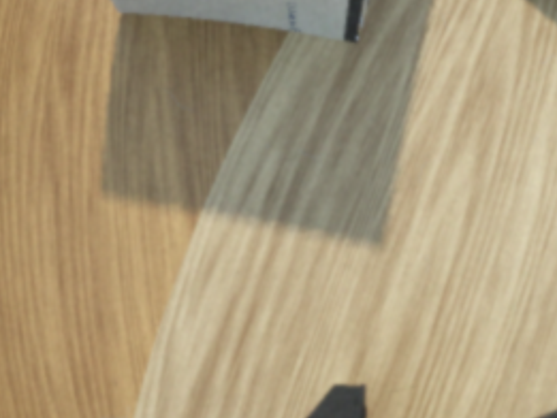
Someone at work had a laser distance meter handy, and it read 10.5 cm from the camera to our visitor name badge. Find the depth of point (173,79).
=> The depth is 14.3 cm.
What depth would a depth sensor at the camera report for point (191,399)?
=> The depth is 12.3 cm.
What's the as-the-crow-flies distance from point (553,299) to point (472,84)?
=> Estimated: 7.2 cm.
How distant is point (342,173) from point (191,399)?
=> My estimate is 7.7 cm.
